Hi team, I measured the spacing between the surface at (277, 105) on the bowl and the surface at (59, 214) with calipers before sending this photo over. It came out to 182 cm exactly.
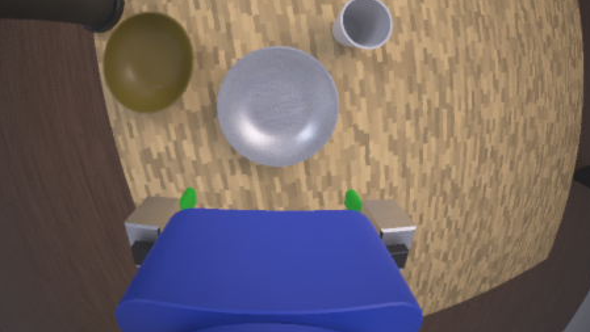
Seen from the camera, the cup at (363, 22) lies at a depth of 43 cm.
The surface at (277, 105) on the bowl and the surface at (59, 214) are 182 cm apart.
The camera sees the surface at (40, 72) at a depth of 105 cm.
